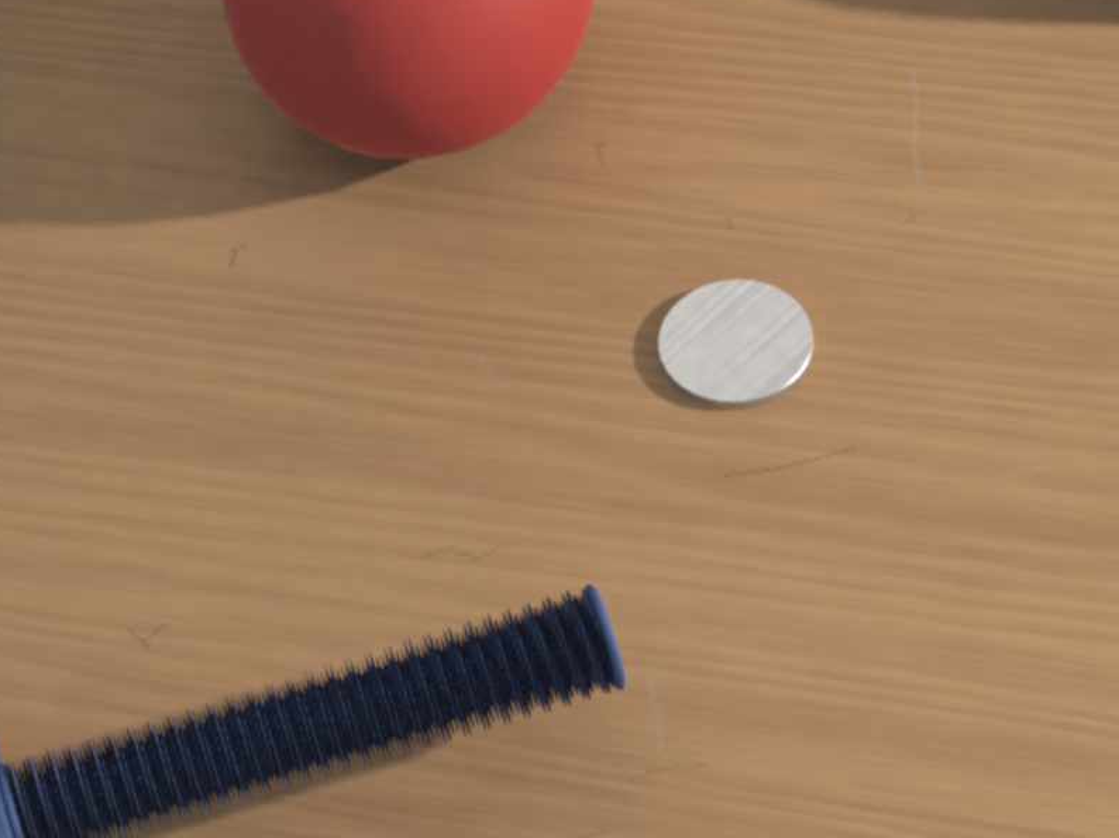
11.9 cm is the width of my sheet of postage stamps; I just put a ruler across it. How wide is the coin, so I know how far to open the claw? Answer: About 2.4 cm.
